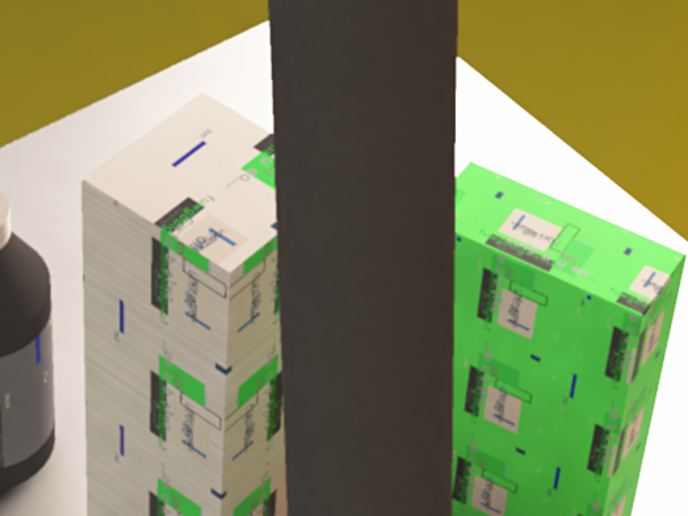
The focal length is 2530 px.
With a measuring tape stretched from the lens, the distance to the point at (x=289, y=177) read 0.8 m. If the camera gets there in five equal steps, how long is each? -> 0.16 m
